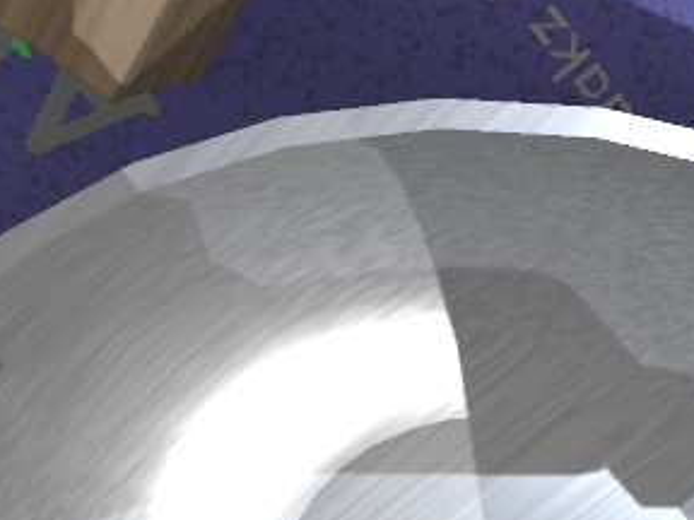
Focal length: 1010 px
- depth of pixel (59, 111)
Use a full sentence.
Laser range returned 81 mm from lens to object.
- The camera sees pixel (59, 111) at a depth of 81 mm.
